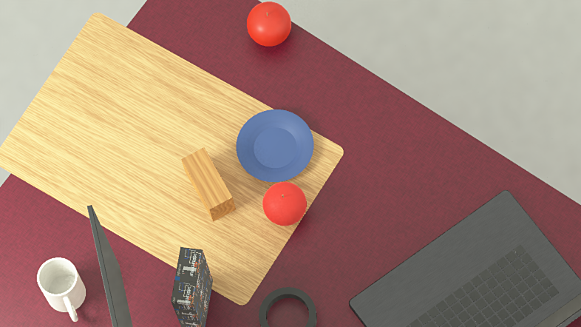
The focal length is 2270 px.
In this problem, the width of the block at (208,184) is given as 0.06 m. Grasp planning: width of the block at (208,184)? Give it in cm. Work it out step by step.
Real span ≈ 6.0 cm (your figure)
No estimate is needed, so the answer is 6.0 cm.
